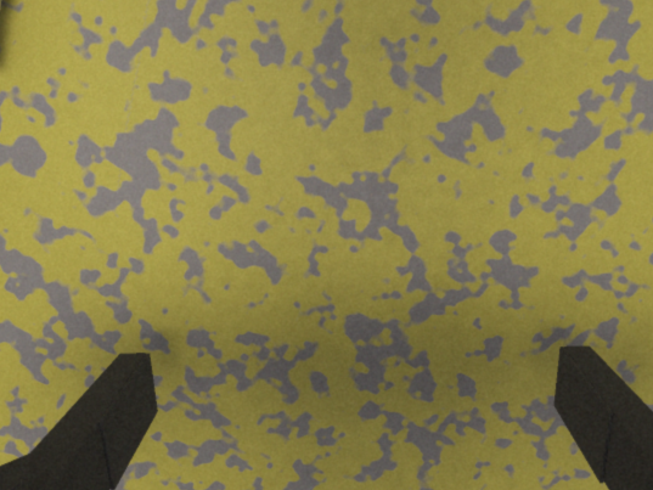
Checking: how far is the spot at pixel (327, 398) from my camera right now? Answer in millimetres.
145 millimeters from the camera.

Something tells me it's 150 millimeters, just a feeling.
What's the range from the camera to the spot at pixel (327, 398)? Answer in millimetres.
Roughly 145 millimeters.

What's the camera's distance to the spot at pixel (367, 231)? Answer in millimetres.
About 129 millimeters.

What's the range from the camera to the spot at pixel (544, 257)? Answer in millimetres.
The camera is 129 millimeters from the spot at pixel (544, 257).

